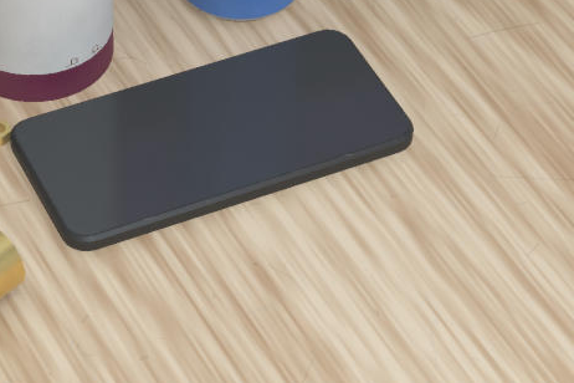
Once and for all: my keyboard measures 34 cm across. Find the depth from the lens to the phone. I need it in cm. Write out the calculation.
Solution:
True size ≈ 14.9 cm
Edges: (35, 192), (384, 84)
Apparent size = √((384 - 35)² + (192 - 84)²) = 365 px
Focal length ≈ 2410 px
Depth = focal length · true size / apparent size = 2410 · 14.9 / 365 = 98.4 cm
